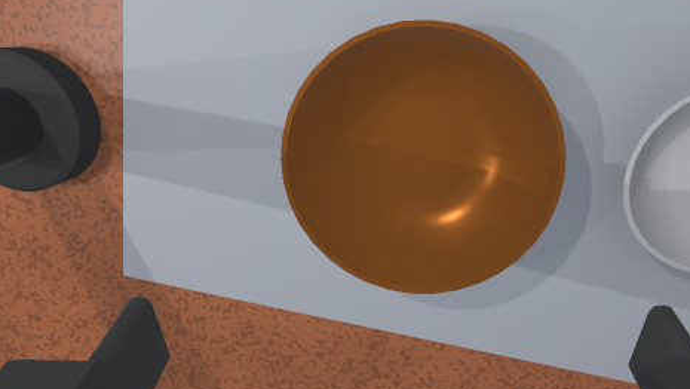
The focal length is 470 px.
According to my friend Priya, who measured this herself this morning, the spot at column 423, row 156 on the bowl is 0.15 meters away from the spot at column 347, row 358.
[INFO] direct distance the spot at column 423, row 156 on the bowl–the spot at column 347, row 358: 0.15 meters.
